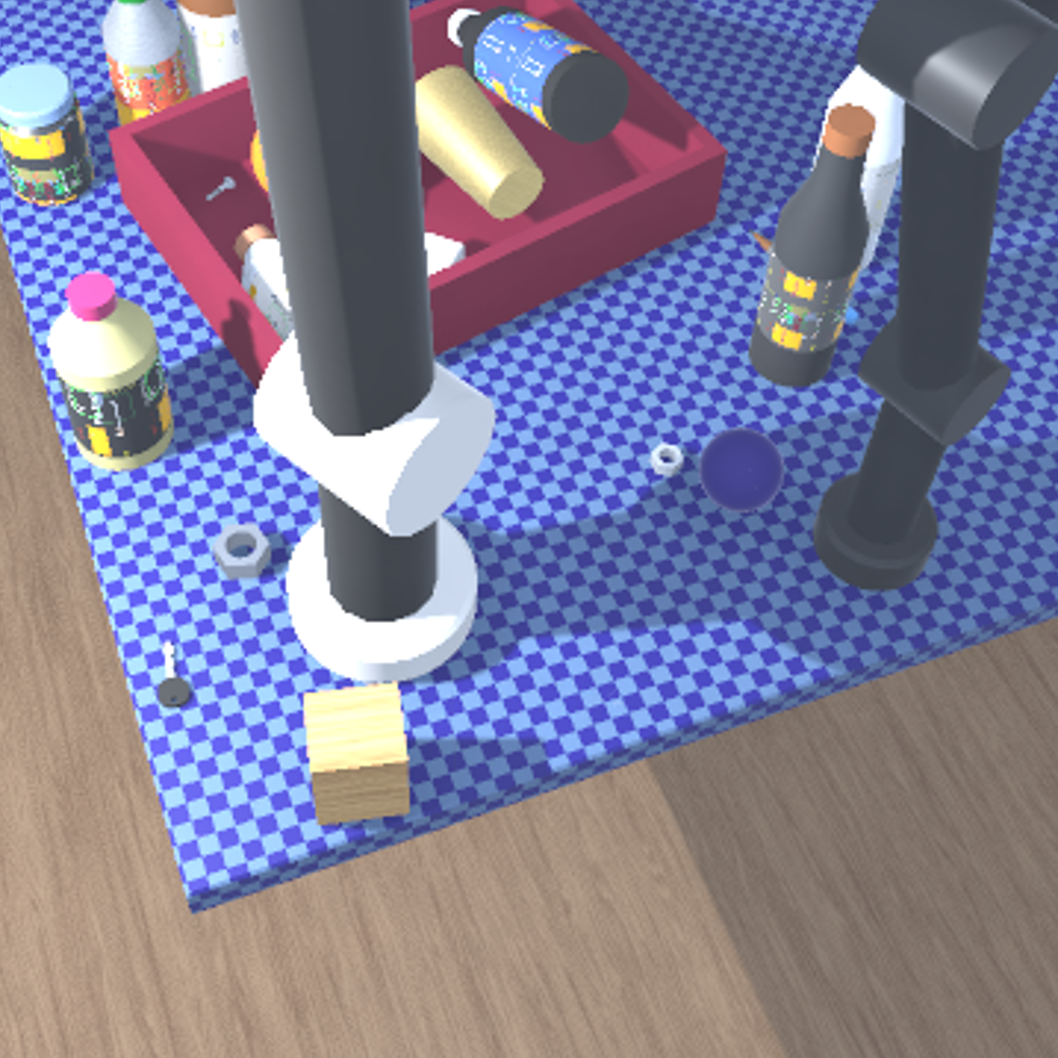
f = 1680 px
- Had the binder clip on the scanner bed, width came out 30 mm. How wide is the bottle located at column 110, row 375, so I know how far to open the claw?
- 65 mm
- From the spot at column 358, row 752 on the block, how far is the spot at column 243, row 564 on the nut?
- 187 mm
